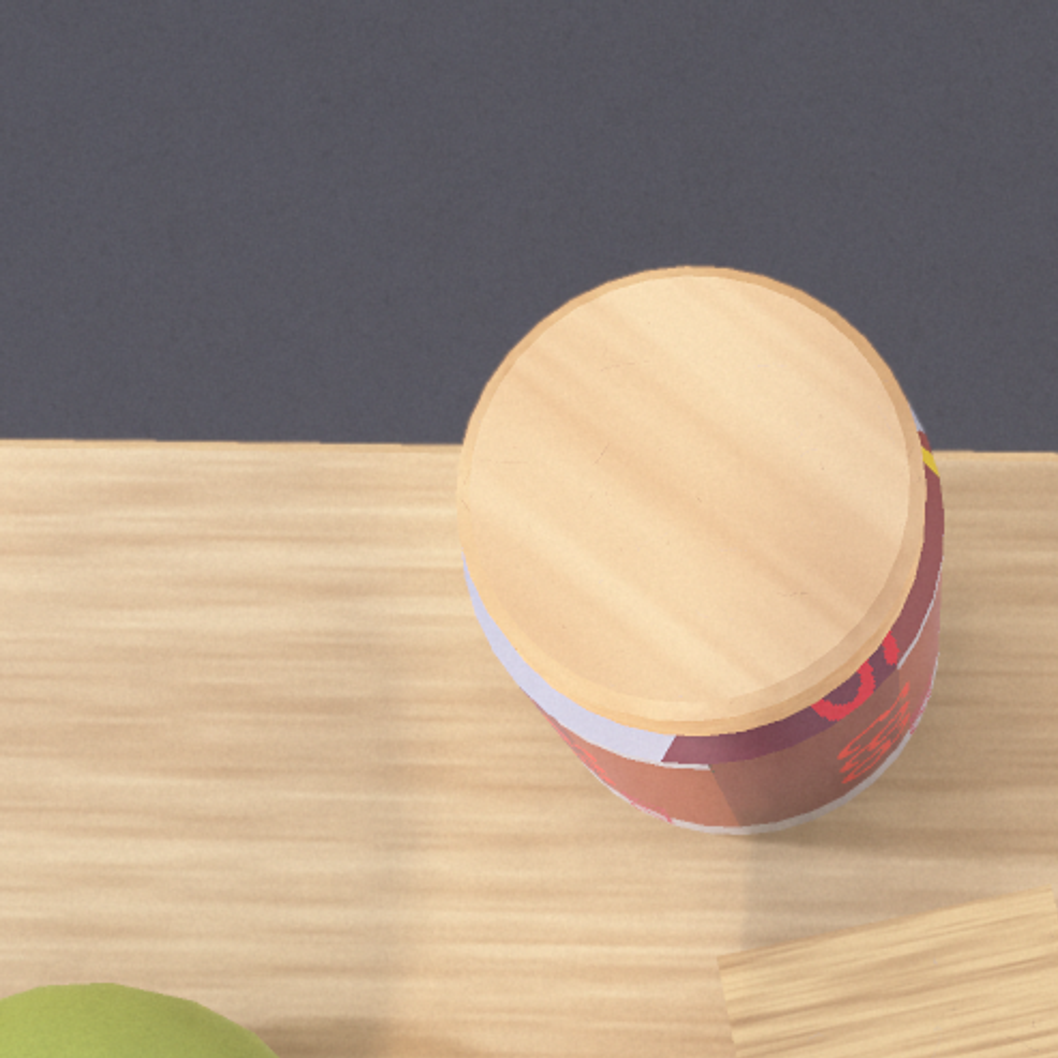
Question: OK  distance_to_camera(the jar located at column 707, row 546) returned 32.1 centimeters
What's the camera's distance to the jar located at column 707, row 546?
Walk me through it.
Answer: Distance from the camera ~ 32.1 cm (given)
No estimate is needed, so the answer is 32.1 cm.
